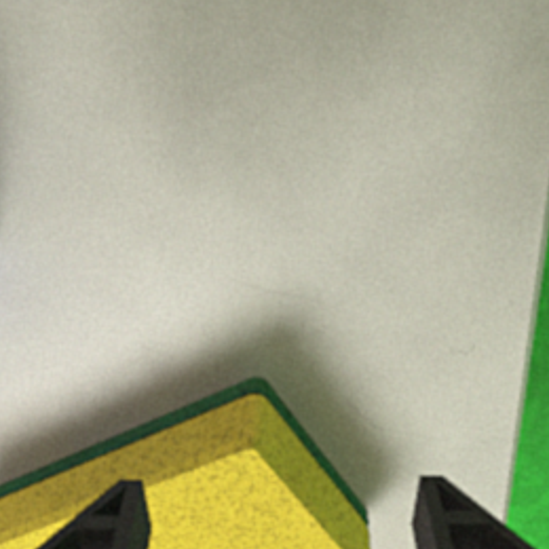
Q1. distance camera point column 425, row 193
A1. The depth is 14.5 cm.

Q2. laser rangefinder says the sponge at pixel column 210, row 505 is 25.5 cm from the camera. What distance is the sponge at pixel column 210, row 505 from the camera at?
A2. Based on your figure, 25.5 cm.

